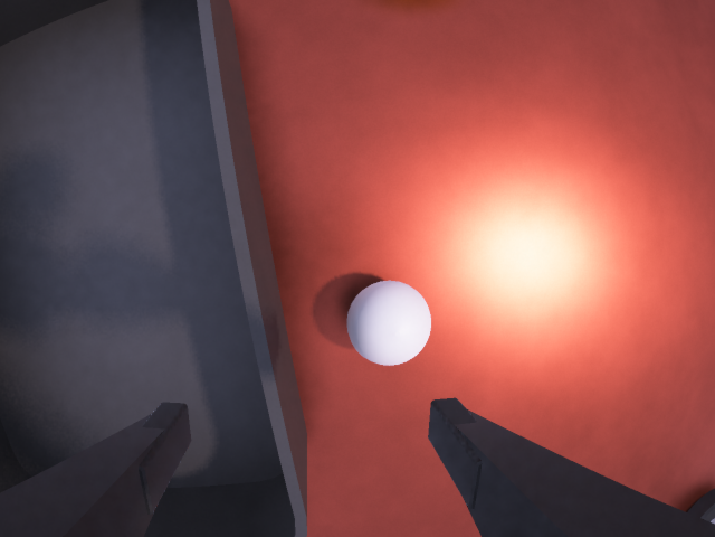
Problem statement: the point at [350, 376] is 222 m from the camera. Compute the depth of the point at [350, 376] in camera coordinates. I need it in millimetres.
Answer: About 222 millimetres, going by the photo. Is 222 m a typo?
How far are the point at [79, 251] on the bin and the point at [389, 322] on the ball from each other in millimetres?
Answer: 165 millimetres
